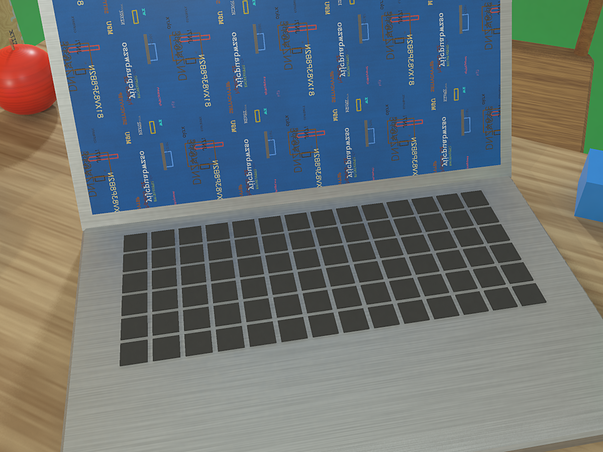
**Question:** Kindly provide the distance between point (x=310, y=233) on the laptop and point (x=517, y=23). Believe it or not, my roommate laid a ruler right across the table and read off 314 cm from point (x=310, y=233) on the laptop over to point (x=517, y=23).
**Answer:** 314 cm.

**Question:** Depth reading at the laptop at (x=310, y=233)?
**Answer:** 62.4 cm.

